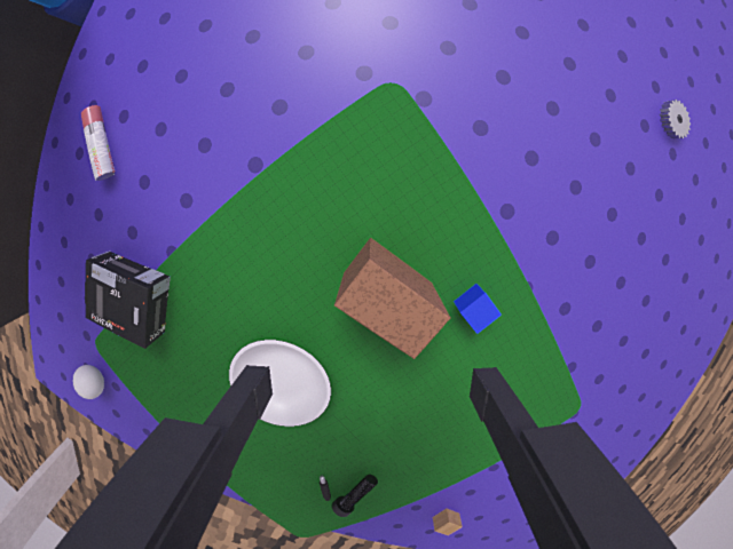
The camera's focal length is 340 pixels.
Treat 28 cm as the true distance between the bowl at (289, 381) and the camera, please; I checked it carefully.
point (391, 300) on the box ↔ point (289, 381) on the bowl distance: 14 cm.
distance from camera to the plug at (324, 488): 31 cm.
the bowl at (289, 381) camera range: 28 cm.
